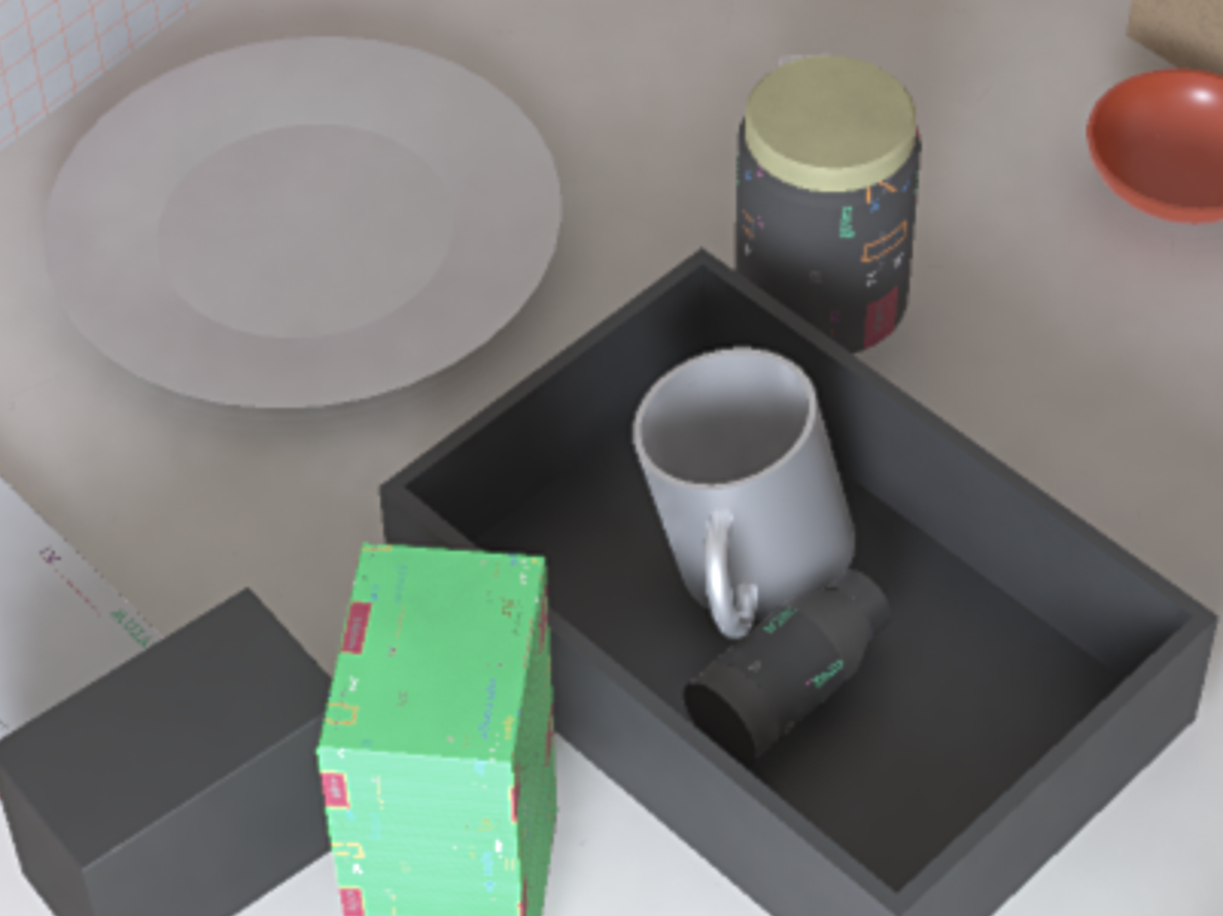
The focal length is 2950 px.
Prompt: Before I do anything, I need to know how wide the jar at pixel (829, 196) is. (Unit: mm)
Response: 81 millimeters, roughly.

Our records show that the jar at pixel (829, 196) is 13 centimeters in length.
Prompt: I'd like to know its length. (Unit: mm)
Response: It's 130 millimeters, as stated.

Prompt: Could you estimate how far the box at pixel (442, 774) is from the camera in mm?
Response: The depth is 1099 millimeters.

